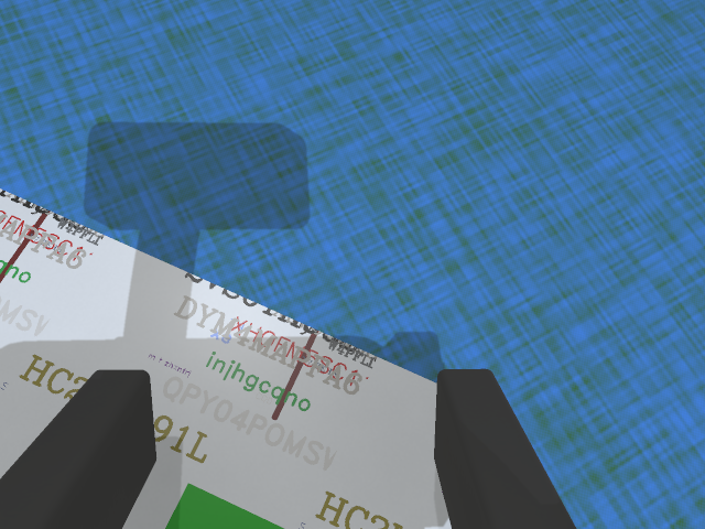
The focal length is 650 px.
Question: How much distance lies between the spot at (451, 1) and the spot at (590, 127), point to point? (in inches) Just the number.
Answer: 2.5

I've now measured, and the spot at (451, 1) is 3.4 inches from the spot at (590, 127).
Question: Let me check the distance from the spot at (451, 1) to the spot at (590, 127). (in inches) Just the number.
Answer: 3.4

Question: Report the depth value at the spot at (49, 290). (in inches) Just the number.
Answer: 9.2

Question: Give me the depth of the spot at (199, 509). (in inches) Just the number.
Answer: 8.3

